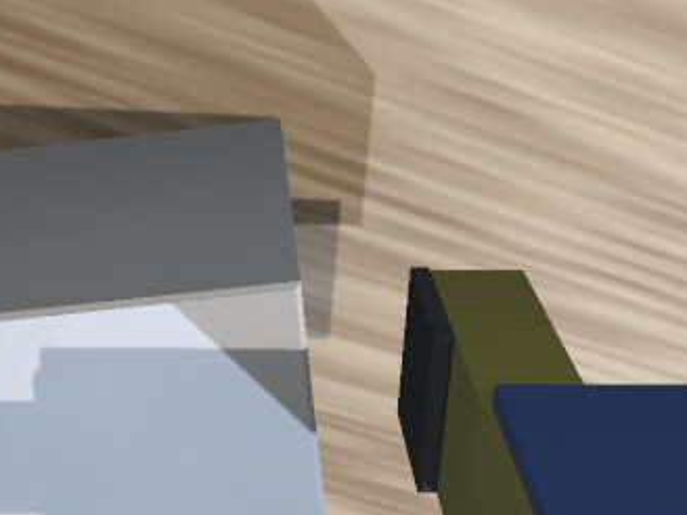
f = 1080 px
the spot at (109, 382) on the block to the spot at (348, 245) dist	0.053 m
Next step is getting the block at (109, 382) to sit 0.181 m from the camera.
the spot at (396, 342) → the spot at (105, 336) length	0.065 m
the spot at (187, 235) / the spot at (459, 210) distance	0.049 m
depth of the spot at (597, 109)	0.146 m
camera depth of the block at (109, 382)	0.108 m
